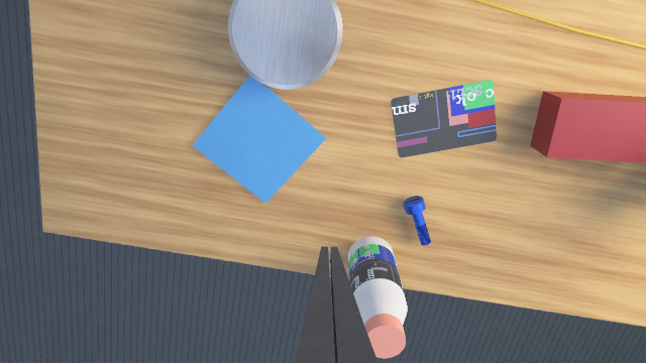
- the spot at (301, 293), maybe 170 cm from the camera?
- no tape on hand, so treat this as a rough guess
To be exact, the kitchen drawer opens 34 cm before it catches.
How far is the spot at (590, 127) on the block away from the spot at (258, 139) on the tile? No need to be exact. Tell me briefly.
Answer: Close to 27 cm.
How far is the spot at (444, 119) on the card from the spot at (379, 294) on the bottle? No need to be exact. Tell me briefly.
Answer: Just about 16 cm.
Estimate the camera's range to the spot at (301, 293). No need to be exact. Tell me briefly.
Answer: Looks like 150 cm.
